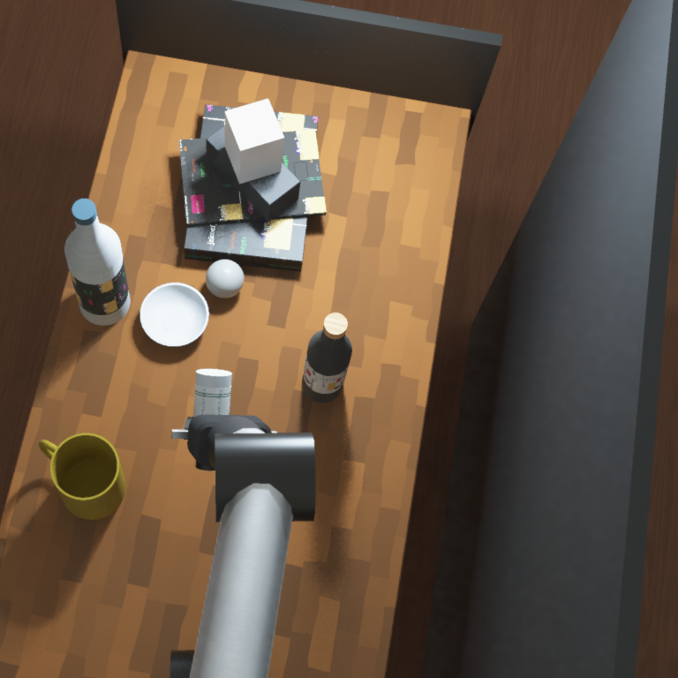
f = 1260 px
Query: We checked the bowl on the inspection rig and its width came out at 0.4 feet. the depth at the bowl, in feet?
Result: Around 7.6 feet.
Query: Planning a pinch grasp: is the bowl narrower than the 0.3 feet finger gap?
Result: No.
